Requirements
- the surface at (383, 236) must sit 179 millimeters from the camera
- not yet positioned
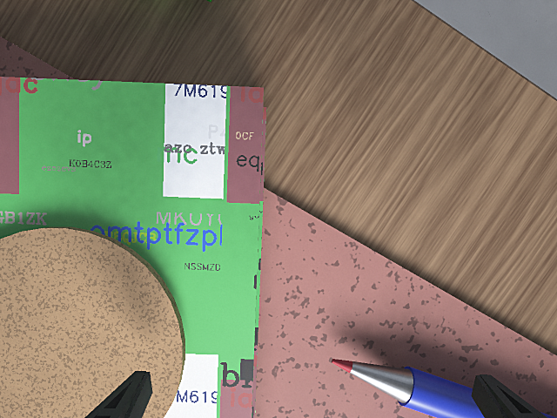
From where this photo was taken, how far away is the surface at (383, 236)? about 161 millimeters
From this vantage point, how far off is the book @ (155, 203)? about 126 millimeters
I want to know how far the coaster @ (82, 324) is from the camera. about 124 millimeters
